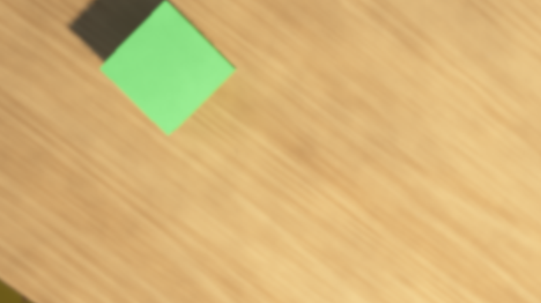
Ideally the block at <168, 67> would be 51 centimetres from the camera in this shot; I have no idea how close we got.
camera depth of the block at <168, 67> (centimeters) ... 38.5
